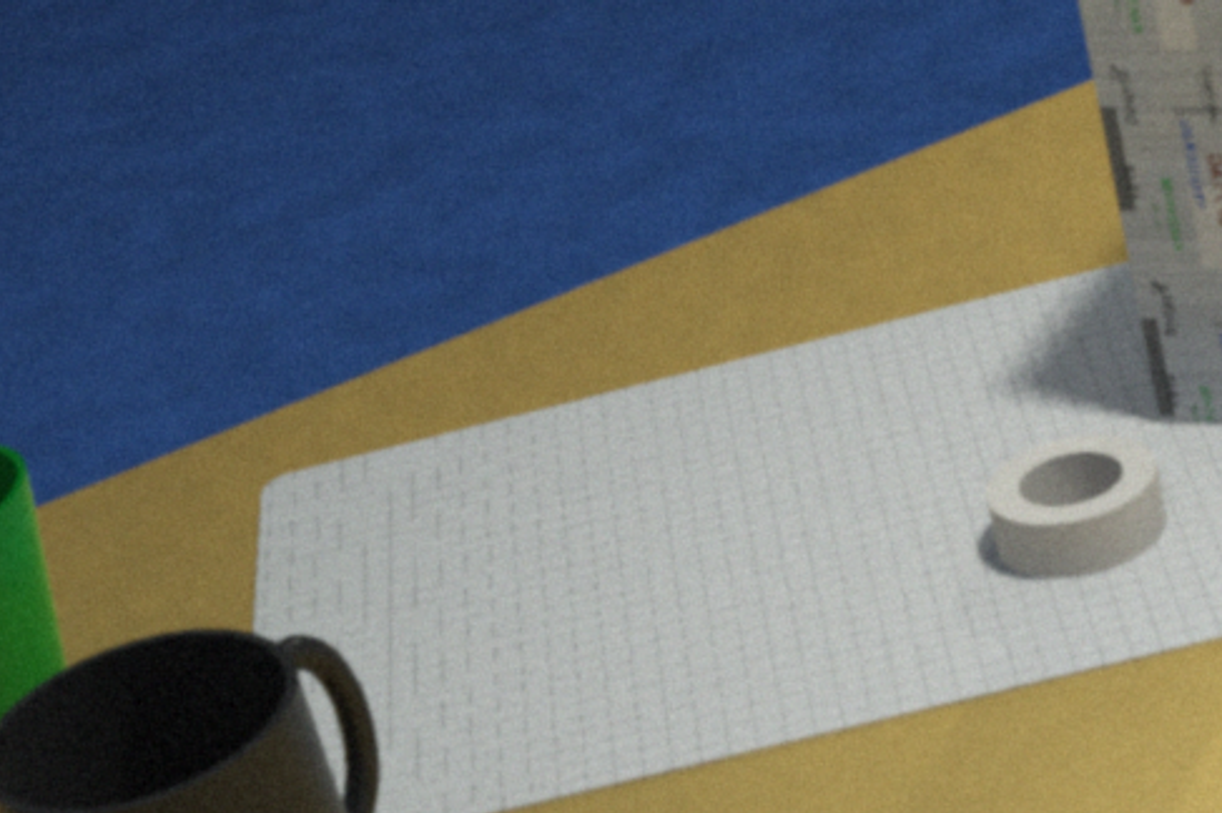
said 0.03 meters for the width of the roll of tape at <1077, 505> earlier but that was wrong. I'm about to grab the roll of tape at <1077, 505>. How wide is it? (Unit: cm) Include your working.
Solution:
Depth ≈ 112.1 cm
Endpoints: (991, 523), (1161, 489)
Apparent size = √((1161 - 991)² + (523 - 489)²) = 173 px
Focal length ≈ 3750 px
Real size = depth × apparent size / focal length = 112.1 × 173 / 3750 = 5.2 cm
